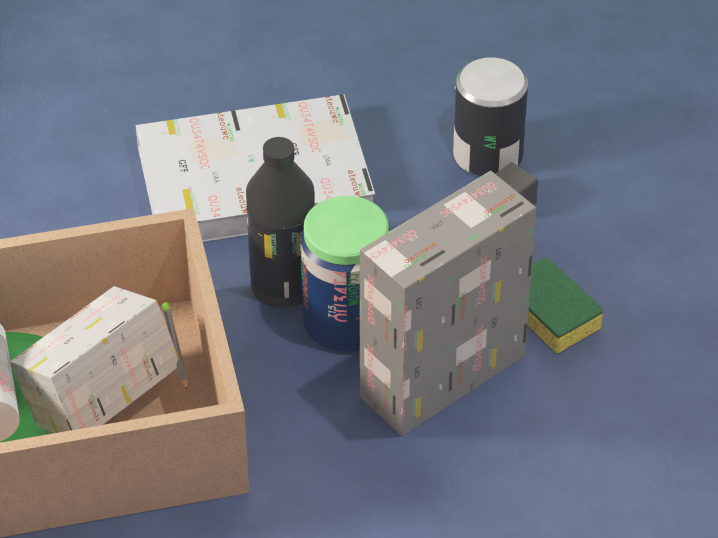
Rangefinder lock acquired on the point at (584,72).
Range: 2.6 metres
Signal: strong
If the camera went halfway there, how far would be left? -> 1.3 metres
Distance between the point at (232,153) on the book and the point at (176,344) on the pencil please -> 0.29 metres
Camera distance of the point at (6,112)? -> 2.56 metres
